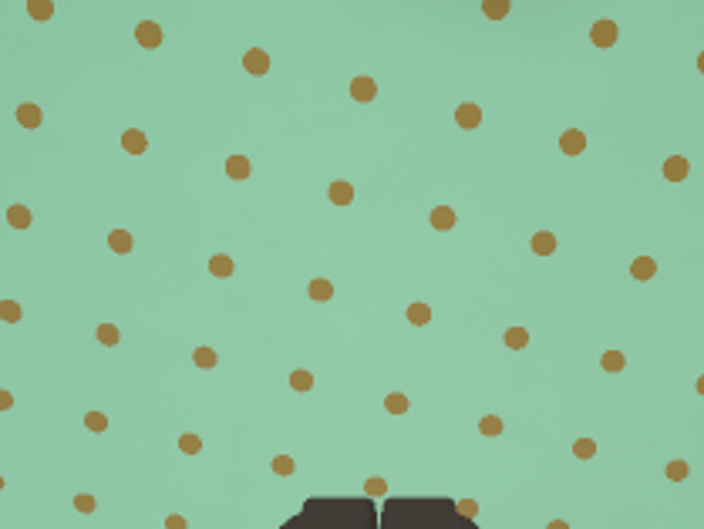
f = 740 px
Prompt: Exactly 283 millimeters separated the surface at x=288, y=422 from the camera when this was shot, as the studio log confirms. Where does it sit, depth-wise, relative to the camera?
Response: 283 millimeters

